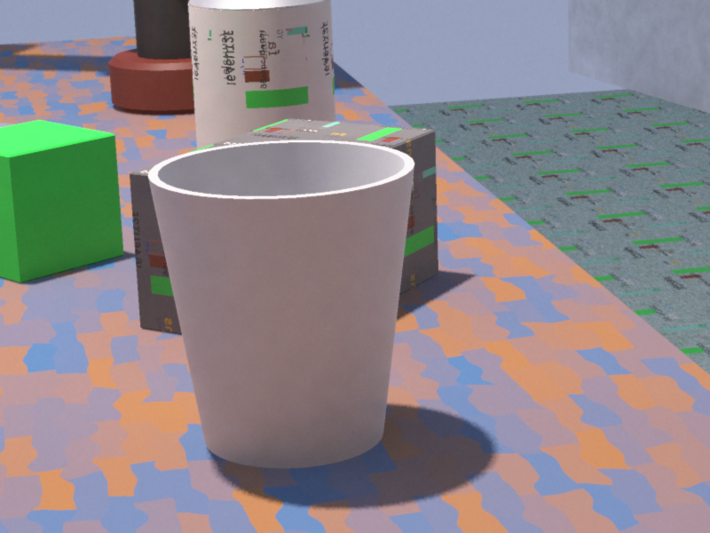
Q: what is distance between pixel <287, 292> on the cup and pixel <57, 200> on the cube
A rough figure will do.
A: Approx. 28 centimeters
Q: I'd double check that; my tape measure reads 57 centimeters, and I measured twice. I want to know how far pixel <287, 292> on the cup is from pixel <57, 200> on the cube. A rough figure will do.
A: 57 centimeters
